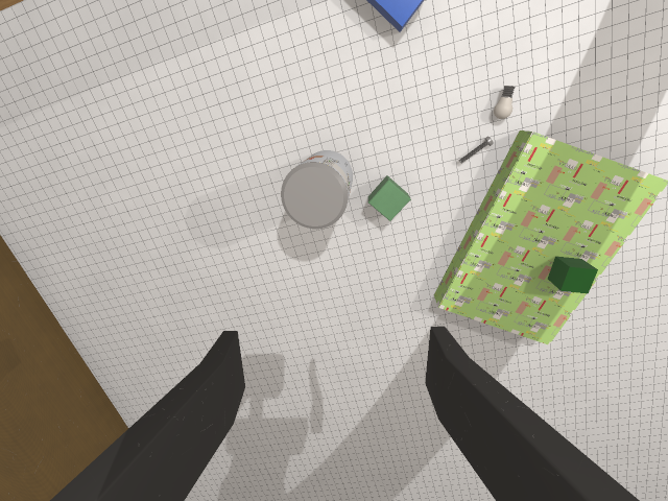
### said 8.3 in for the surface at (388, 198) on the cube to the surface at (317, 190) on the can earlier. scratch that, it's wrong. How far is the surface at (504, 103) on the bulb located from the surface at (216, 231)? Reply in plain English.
The vector from the surface at (504, 103) on the bulb to the surface at (216, 231) has a length of 15.6 in.

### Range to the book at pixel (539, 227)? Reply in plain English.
Relative to the camera, the book at pixel (539, 227) sits at a depth of 15.6 in.

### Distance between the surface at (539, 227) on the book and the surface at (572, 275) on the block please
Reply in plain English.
A straight line from the surface at (539, 227) on the book to the surface at (572, 275) on the block would be 2.6 in long.

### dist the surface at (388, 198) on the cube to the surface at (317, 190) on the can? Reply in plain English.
From the surface at (388, 198) on the cube to the surface at (317, 190) on the can it is 4.6 in.

